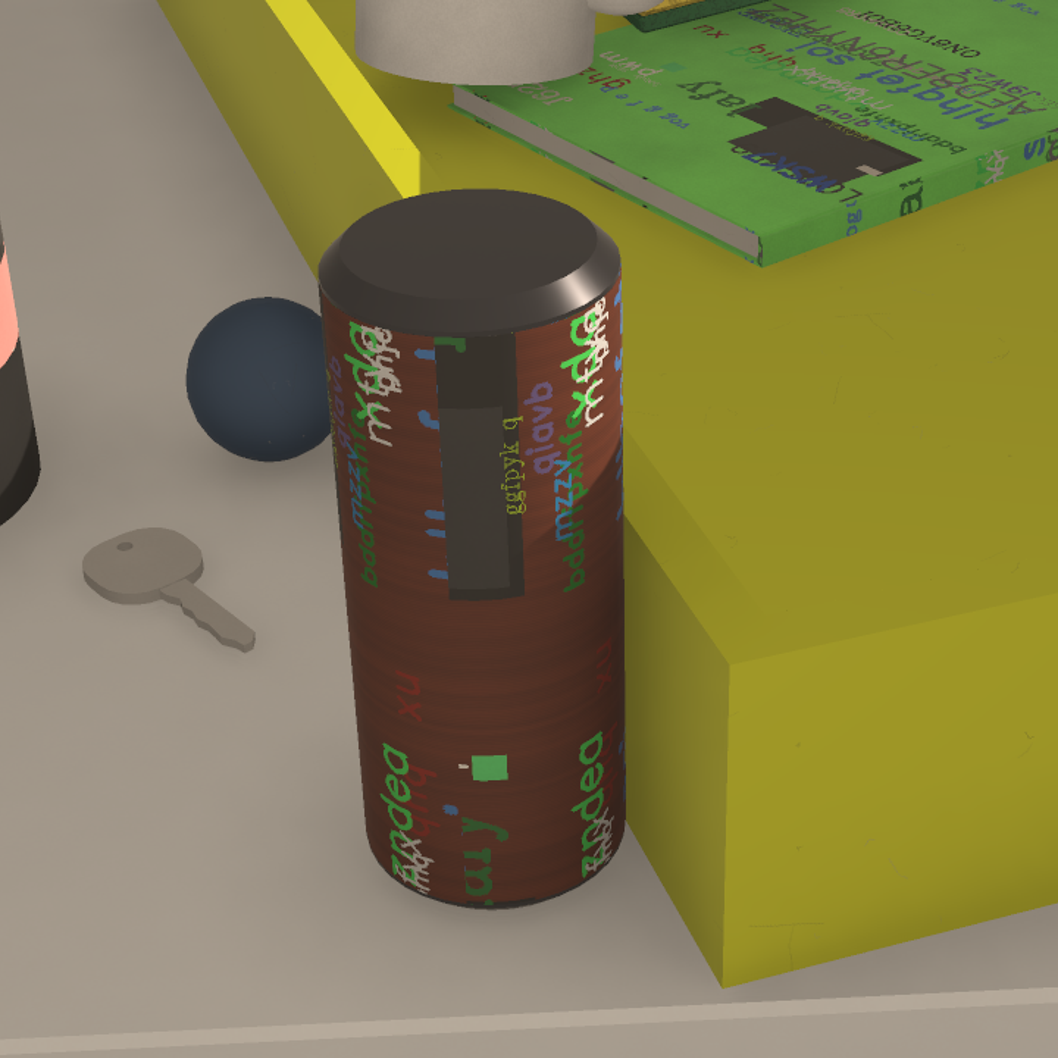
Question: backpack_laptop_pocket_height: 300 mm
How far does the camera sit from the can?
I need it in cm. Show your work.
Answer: Real span ≈ 5.2 cm
Endpoints: (341, 551), (623, 546)
Span in pixels = √((623 - 341)² + (551 - 546)²) = 282 px
Focal length ≈ 2260 px
Depth = focal length · real span / span in pixels = 2260 · 5.2 / 282 = 41.7 cm
